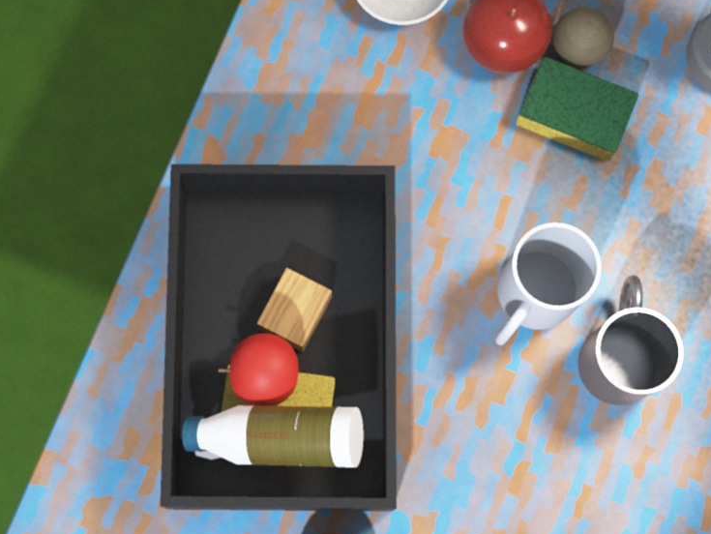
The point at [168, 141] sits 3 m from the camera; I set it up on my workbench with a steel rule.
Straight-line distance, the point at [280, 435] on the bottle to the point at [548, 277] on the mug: 0.4 m.
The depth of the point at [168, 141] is 3 m.
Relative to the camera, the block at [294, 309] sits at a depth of 1.7 m.
